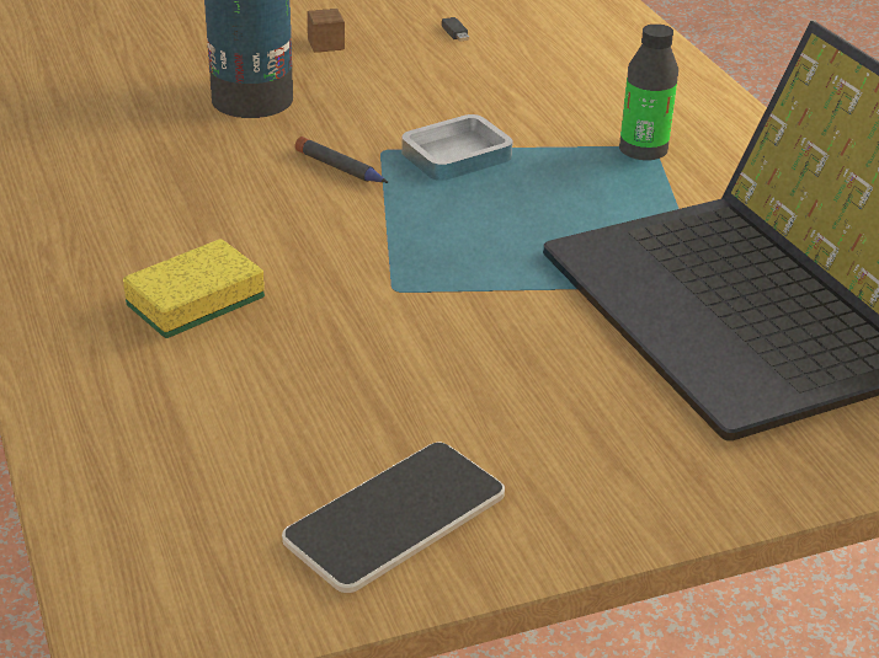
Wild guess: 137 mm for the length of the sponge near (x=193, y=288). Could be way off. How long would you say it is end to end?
110 mm.
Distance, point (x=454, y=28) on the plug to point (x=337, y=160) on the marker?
342 mm.
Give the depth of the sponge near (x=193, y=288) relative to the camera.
1274 mm.
